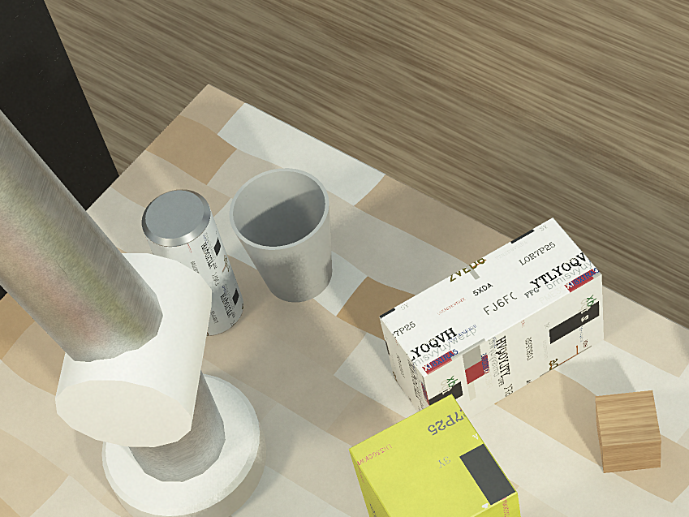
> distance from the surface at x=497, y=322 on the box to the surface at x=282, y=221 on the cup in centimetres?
23.3 cm
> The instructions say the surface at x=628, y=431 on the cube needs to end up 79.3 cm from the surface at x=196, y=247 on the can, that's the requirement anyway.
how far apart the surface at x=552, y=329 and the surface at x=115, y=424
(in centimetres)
33 cm
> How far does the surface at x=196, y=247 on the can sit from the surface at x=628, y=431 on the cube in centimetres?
34.4 cm
